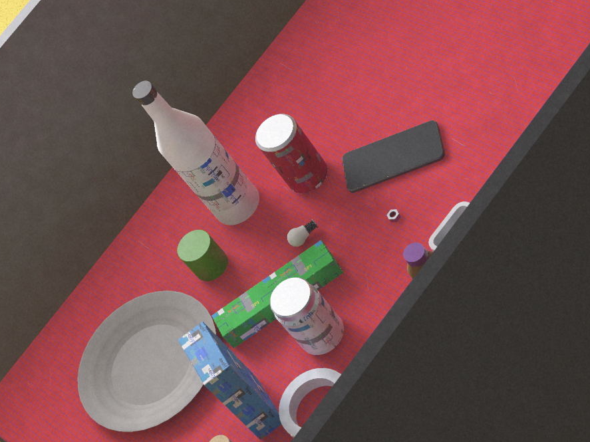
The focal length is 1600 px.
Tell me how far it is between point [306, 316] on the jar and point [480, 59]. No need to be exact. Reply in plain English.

~0.5 meters

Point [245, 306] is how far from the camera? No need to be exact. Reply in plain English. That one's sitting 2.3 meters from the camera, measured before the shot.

2.3 meters.

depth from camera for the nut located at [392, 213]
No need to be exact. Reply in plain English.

2.3 meters from the camera.

